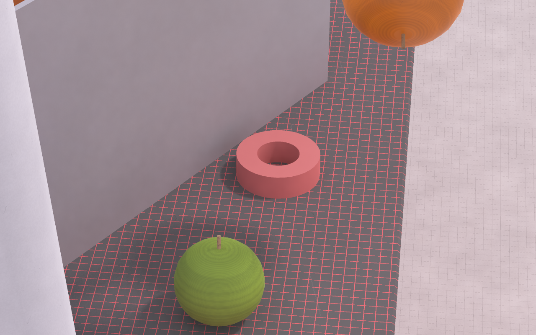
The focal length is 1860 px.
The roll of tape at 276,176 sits 1.37 m from the camera.
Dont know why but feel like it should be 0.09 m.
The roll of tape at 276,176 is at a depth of 1.37 m.
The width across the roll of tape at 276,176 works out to 0.06 m.
